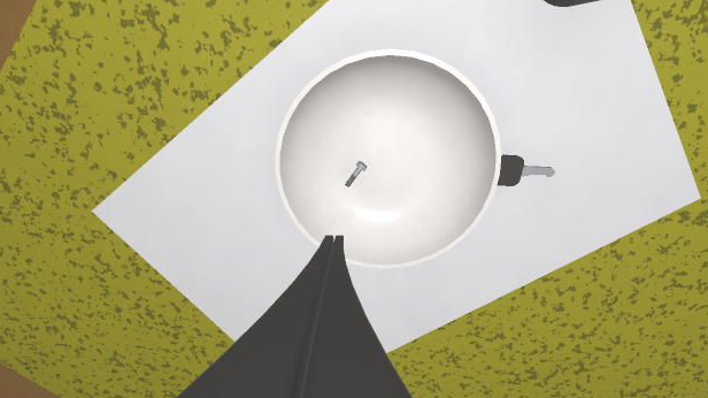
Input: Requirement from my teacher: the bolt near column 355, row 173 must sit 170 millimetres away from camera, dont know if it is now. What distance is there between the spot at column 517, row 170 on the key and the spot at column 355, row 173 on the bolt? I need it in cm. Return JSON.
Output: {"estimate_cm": 11.5}
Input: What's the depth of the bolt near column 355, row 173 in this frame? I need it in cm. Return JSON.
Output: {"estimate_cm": 21.4}
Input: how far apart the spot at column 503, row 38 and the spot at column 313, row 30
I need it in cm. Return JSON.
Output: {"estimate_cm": 11.9}
